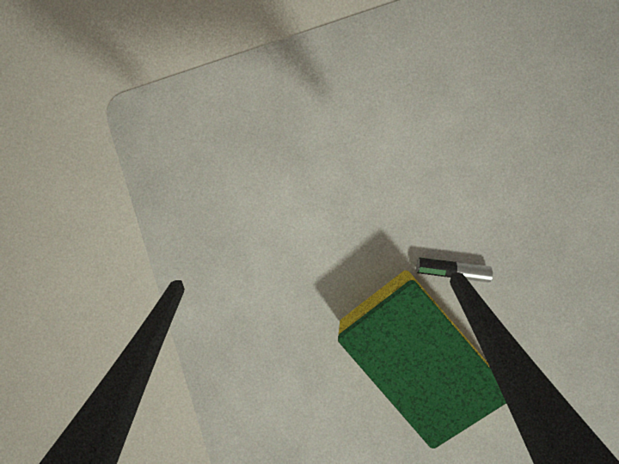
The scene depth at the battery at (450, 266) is 20.8 cm.
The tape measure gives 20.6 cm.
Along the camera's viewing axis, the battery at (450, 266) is 20.6 cm out.
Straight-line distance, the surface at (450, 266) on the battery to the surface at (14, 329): 33.5 cm.
